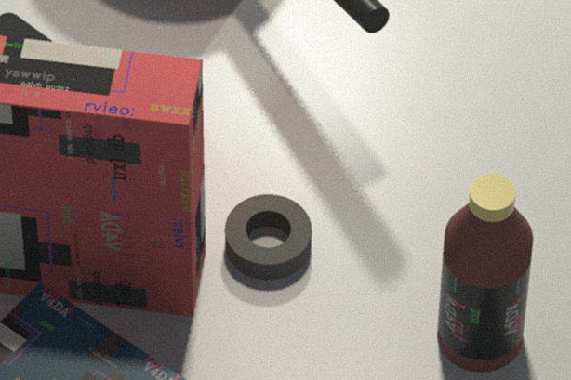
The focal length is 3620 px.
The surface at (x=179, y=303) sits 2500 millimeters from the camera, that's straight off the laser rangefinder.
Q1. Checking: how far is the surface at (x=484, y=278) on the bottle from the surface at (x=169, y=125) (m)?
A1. 0.24 metres

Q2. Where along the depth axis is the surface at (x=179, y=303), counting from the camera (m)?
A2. 2.5 metres

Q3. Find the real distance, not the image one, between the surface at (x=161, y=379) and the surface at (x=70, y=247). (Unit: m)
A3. 0.13 metres

